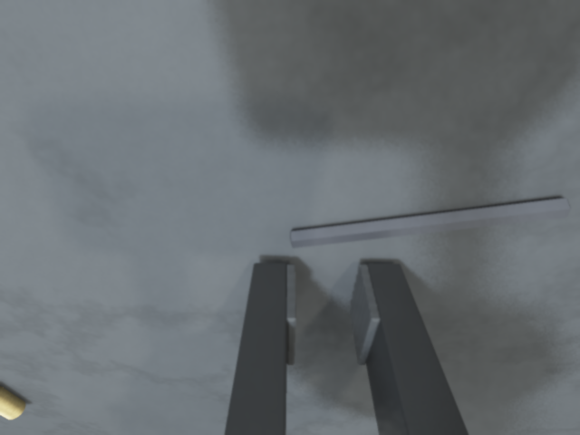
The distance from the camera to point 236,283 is 9.6 cm.
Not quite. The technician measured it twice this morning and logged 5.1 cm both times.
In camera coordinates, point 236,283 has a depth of 5.1 cm.
